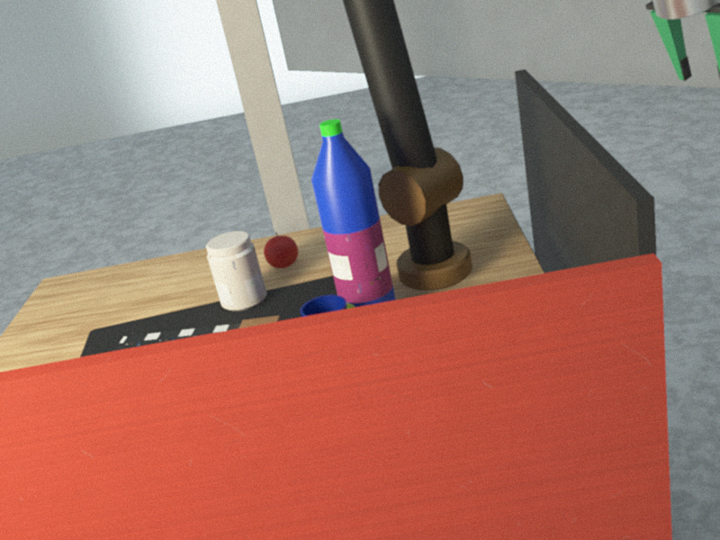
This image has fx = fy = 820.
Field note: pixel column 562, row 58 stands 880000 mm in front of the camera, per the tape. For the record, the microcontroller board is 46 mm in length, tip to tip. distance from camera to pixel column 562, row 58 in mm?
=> It looks closer to 4818 mm, so I'd double-check that 880000 mm.
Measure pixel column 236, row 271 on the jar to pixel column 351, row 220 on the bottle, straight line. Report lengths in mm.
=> 263 mm
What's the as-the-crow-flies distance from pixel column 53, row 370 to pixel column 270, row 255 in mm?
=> 742 mm
